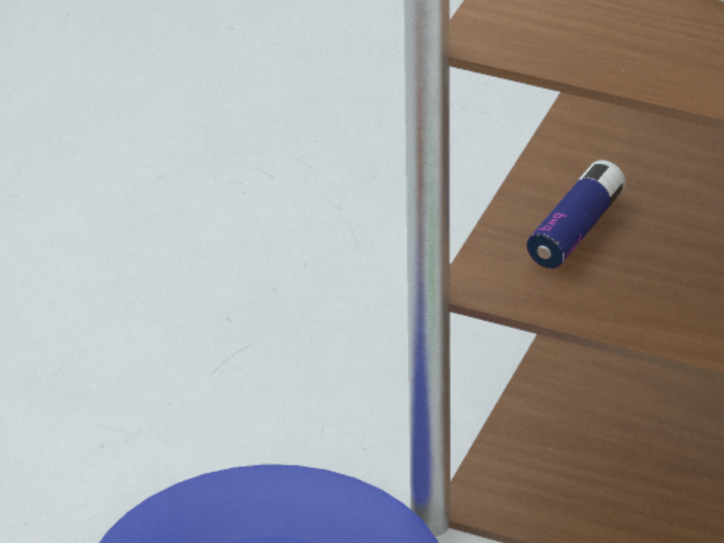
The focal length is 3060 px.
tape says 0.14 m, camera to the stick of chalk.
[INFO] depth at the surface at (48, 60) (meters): 1.94
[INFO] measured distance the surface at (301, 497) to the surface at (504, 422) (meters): 0.13
